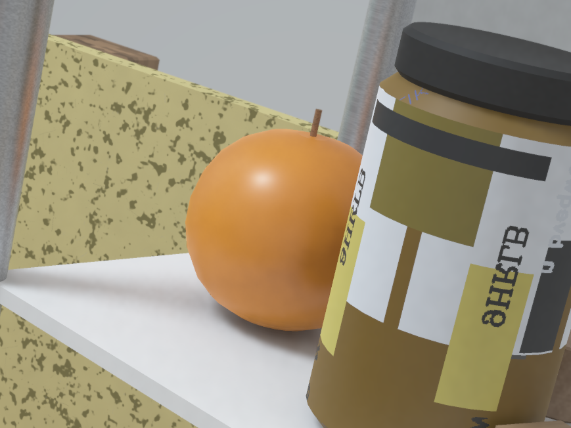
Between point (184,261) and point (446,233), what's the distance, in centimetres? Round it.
Measured in 3D, the distance from point (184,261) to point (446,233) is 20 cm.

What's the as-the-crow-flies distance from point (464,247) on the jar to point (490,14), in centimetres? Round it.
Measured point to point, point (464,247) on the jar and point (490,14) are 451 cm apart.

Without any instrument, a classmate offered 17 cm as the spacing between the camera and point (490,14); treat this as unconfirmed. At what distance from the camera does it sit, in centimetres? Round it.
The camera is separated from point (490,14) by 481 cm.

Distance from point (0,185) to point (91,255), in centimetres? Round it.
Taking depth into account, point (91,255) and point (0,185) are 52 cm apart.

